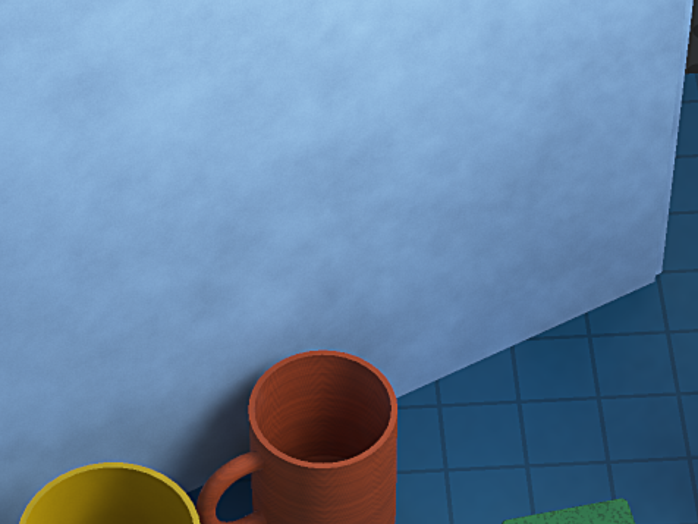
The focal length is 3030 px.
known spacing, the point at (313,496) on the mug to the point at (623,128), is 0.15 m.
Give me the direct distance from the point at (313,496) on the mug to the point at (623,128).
0.15 m

